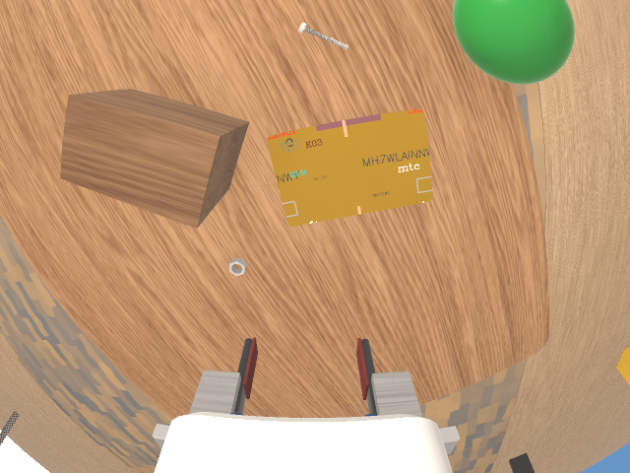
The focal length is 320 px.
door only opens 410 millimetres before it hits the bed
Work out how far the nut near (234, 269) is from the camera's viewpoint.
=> Approx. 199 millimetres
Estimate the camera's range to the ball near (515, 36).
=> Approx. 93 millimetres
